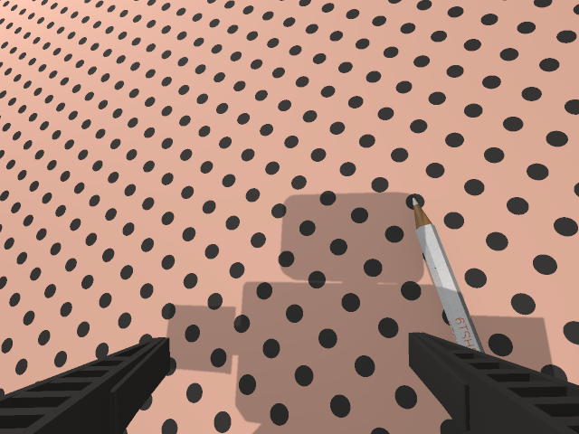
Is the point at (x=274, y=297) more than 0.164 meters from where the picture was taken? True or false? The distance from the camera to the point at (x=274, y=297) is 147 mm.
False.
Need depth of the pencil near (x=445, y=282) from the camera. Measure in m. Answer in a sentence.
In camera coordinates, the pencil near (x=445, y=282) has a depth of 0.124 meters.
